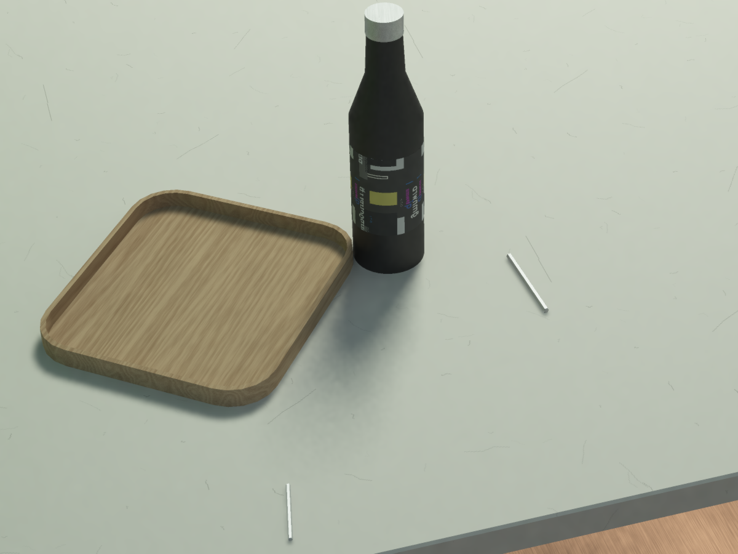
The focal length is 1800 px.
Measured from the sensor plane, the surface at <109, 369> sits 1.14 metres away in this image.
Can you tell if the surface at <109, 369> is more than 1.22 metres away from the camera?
No.
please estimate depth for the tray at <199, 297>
Around 1.2 metres.
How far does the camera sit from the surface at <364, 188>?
Around 1.18 metres.
